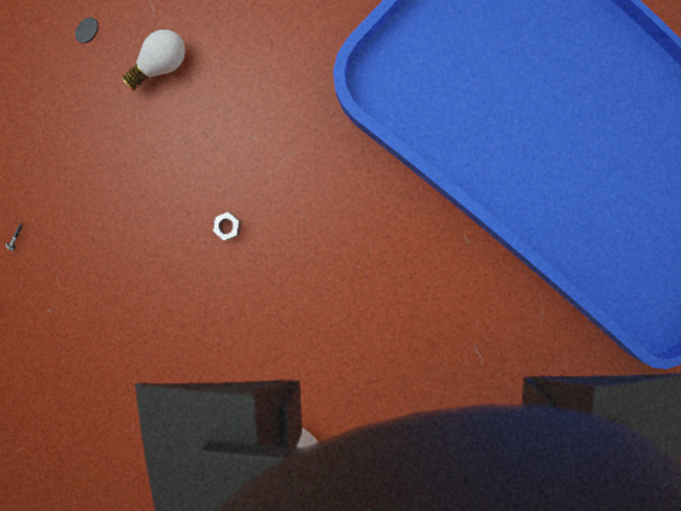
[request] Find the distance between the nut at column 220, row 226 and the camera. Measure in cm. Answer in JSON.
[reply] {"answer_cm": 25.1}
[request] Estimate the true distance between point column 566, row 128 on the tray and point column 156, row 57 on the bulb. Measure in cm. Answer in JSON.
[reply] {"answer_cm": 22.9}
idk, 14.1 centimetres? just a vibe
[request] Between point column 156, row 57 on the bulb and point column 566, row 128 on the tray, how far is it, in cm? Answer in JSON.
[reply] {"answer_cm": 22.9}
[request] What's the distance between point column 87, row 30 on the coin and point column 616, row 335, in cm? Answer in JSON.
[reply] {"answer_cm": 36.6}
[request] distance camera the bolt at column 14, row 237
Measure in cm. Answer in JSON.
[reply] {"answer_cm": 25.8}
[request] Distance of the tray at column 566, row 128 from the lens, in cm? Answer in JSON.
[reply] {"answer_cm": 23.6}
